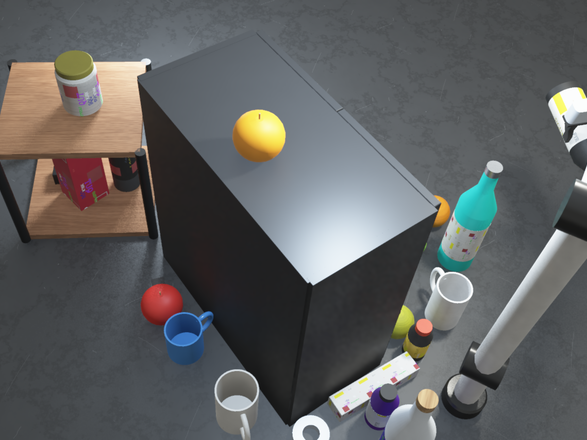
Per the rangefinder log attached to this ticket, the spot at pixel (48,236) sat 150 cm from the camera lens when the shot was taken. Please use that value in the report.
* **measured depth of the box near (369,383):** 132 cm
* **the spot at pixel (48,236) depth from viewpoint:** 150 cm
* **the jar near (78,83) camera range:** 129 cm
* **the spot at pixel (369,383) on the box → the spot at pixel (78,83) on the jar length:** 77 cm
